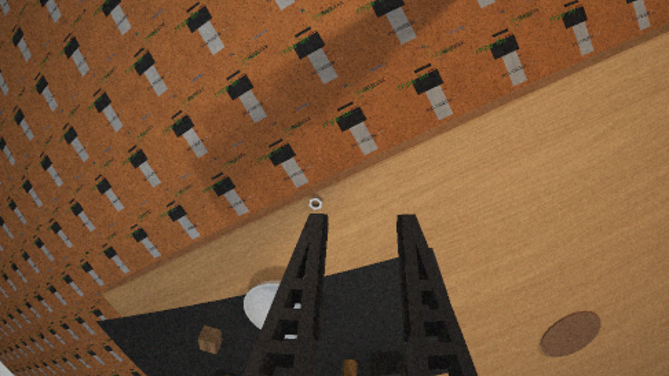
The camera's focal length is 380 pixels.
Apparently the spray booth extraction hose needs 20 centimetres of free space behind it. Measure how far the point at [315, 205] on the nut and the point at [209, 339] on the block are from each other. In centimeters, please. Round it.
28 centimetres or so.

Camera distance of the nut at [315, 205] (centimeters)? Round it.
The nut at [315, 205] sits about 40 centimetres away.

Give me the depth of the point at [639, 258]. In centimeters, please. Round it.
Somewhere near 39 centimetres.

